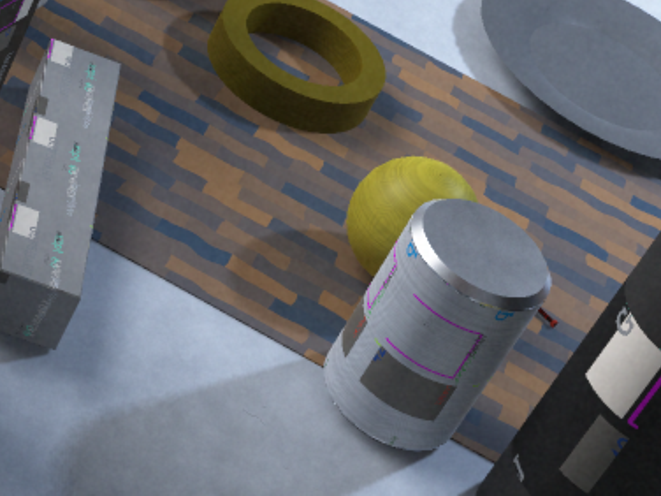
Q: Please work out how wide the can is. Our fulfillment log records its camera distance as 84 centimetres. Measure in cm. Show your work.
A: Distance ≈ 84.0 cm (from the question)
Edge pixels: (372, 283), (497, 366)
Apparent size = √((497 - 372)² + (366 - 283)²) = 150 px
Focal length ≈ 2060 px
Real size = distance · apparent size / focal length = 84.0 · 150 / 2060 = 6.1 cm
